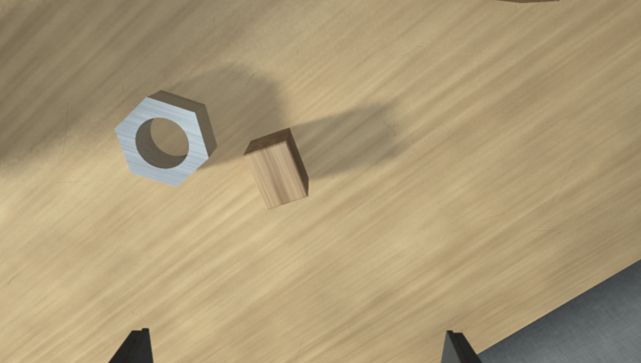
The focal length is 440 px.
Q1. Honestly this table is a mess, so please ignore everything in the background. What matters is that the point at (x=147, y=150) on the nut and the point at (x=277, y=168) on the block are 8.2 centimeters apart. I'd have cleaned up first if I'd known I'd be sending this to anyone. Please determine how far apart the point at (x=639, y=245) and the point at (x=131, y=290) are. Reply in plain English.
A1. The 3D distance between the point at (x=639, y=245) and the point at (x=131, y=290) comes to 36.4 centimeters.

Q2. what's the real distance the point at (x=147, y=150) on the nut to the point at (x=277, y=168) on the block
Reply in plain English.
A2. The Euclidean distance from the point at (x=147, y=150) on the nut to the point at (x=277, y=168) on the block measures 8.2 centimeters.

